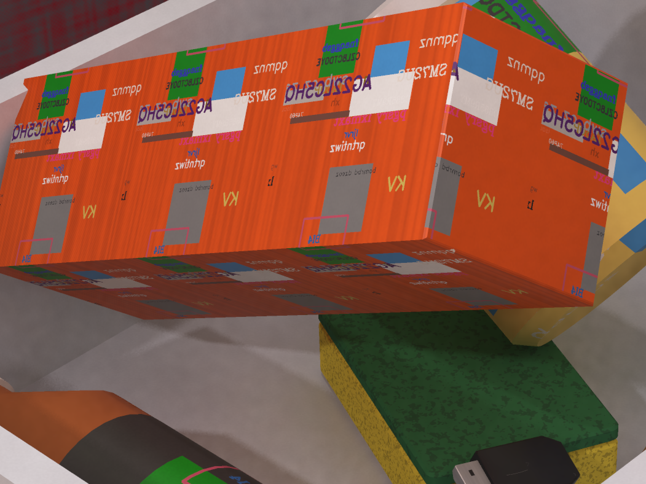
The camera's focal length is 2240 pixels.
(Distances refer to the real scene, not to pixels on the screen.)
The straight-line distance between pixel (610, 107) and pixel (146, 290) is 17.8 cm.
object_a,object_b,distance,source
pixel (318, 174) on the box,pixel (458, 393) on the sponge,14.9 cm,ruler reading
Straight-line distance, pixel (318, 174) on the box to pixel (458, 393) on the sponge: 14.9 cm.
